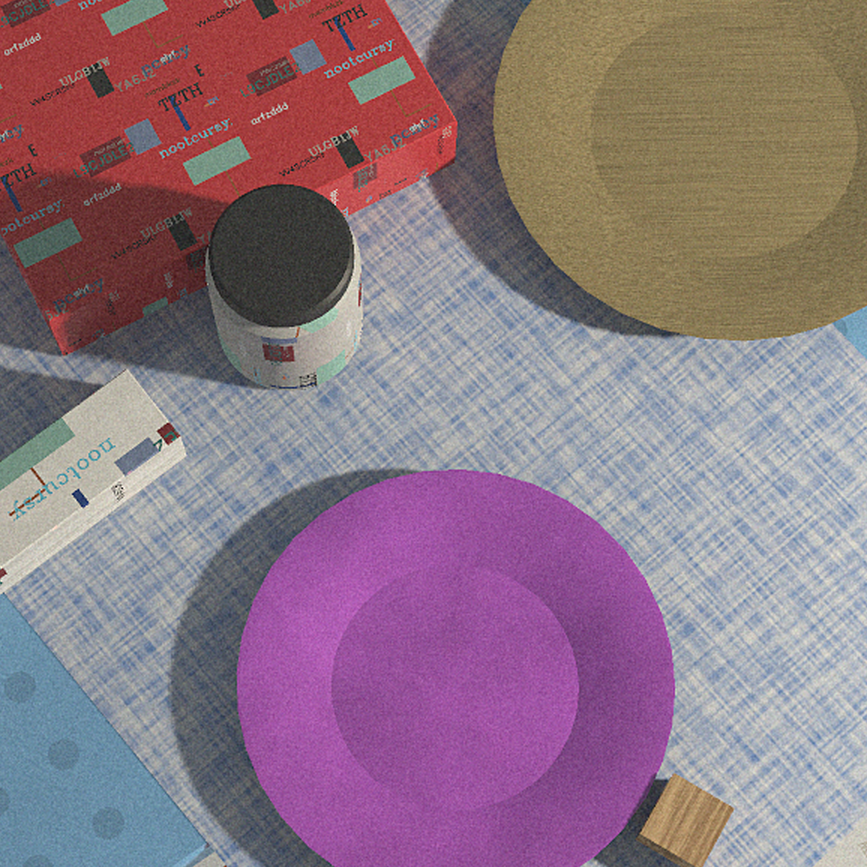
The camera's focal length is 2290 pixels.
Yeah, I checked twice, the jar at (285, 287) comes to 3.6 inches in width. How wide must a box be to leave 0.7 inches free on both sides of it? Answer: That comes to 5 inches.
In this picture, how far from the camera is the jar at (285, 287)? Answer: The camera is 53 inches from the jar at (285, 287).
